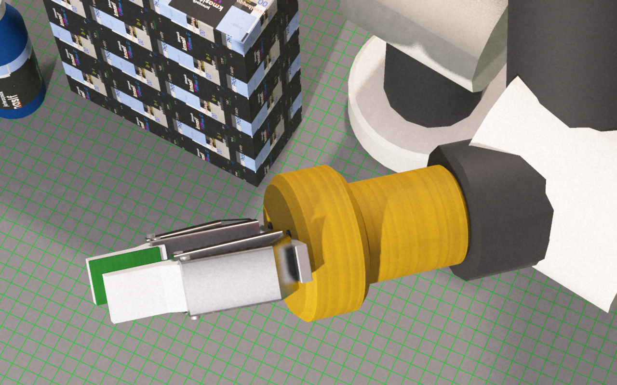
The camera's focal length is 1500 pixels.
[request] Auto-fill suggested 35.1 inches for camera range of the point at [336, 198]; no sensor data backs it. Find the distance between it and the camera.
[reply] That's 28.9 inches.
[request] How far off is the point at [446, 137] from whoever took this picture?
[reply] Estimated at 42.1 inches.
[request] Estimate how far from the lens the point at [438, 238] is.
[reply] About 29.8 inches from the camera.
